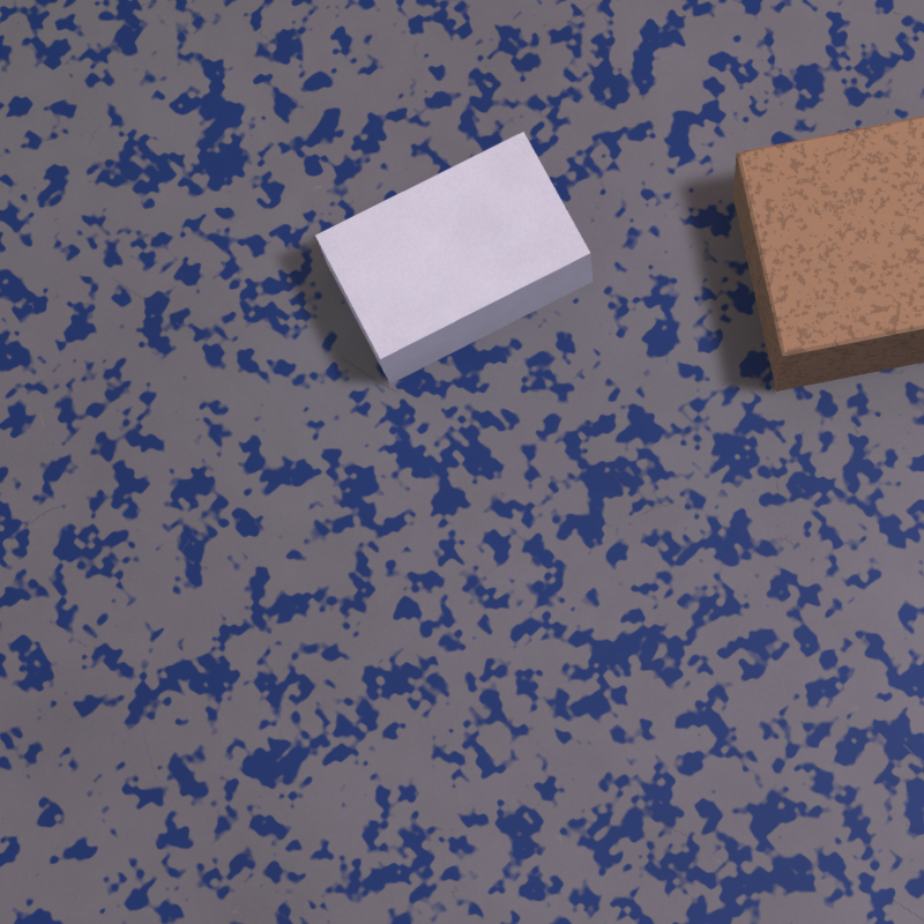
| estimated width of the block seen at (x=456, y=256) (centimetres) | 4.3 |
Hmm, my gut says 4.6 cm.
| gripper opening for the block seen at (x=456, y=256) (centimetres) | 4.3 |
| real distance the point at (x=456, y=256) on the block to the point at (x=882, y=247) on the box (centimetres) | 11 |
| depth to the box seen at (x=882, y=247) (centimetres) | 63.7 |
